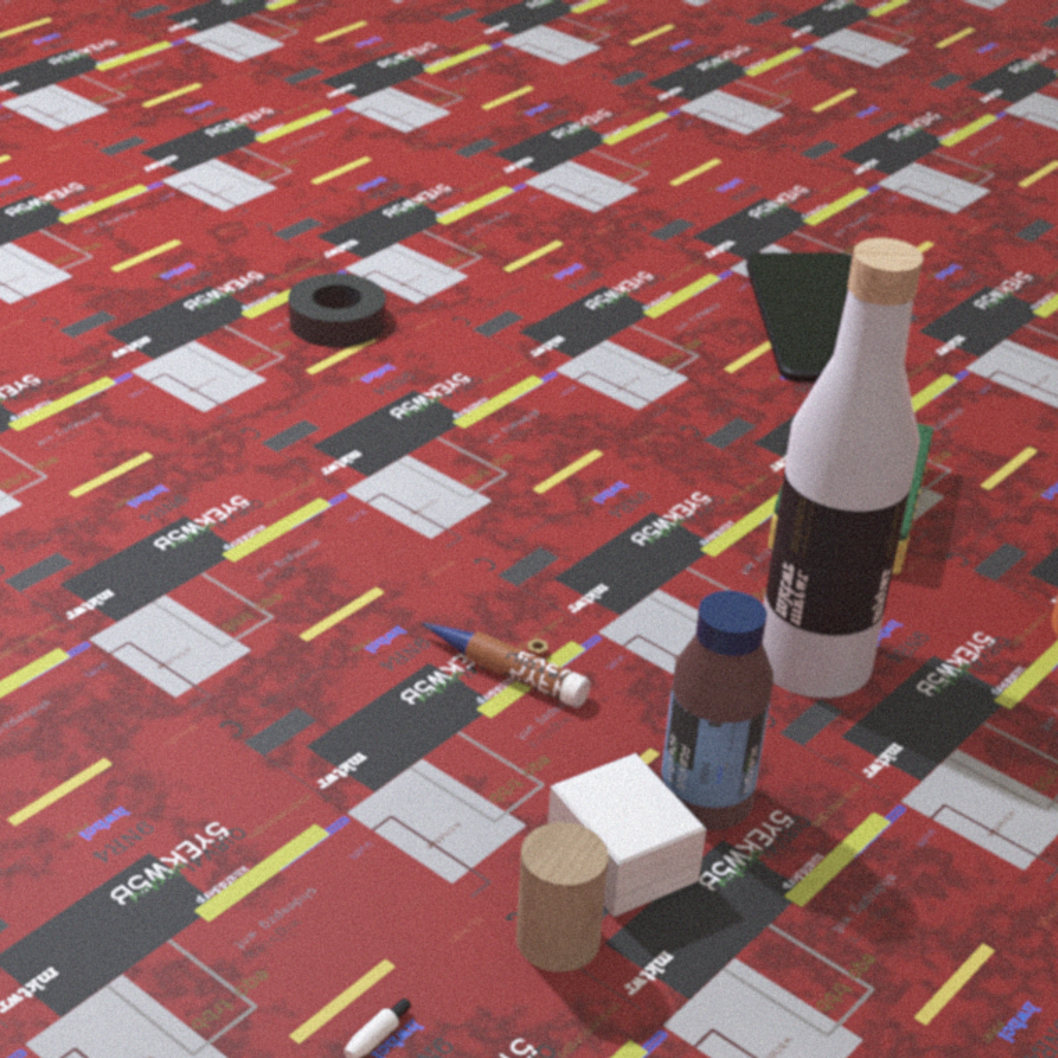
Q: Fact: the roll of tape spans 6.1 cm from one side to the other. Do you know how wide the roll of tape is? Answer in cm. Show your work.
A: Physical span ≈ 6.1 cm (given)
So the width is 6.1 cm.
